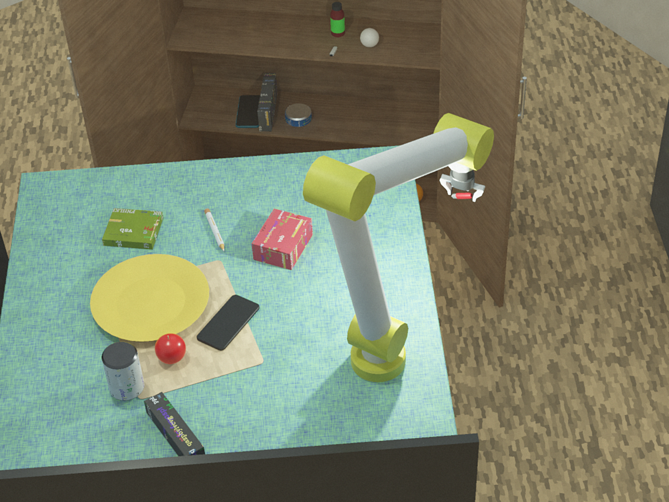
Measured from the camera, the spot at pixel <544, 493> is 12 ft away.
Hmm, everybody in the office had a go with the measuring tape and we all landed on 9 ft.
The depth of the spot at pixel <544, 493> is 9 ft.
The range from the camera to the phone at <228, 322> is 7 ft.
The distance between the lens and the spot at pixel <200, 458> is 6 ft.
